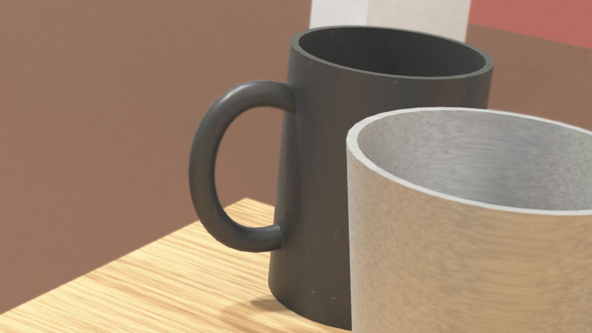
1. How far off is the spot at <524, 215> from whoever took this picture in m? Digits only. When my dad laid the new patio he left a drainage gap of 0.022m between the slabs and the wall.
0.308
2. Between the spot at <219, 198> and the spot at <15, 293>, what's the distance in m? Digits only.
0.697
